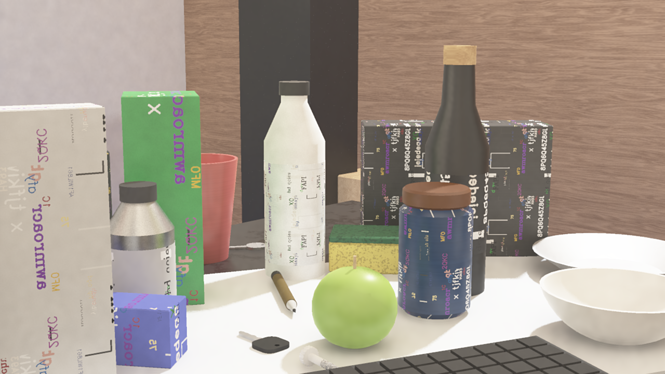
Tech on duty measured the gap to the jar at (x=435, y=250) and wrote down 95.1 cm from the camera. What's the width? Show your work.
Distance ≈ 95.1 cm (as stated)
Edge pixels: (398, 249), (471, 251)
Size in the image = √((471 − 398)² + (251 − 249)²) = 73 px
Focal length ≈ 850 px
Physical size = distance × size in the image ÷ focal length = 95.1 × 73 ÷ 850 = 8.2 cm
